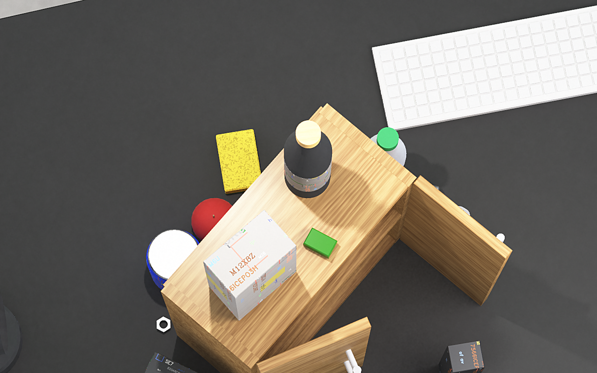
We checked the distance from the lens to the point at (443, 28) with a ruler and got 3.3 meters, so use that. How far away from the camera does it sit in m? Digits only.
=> 3.3
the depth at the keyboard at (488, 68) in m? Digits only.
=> 3.3
